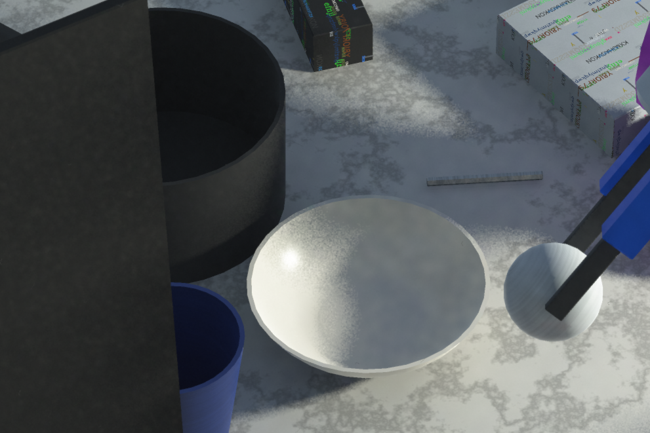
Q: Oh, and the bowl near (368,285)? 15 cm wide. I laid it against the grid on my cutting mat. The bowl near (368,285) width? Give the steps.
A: True span = 15.0 cm (given)
So the width is 15.0 cm.
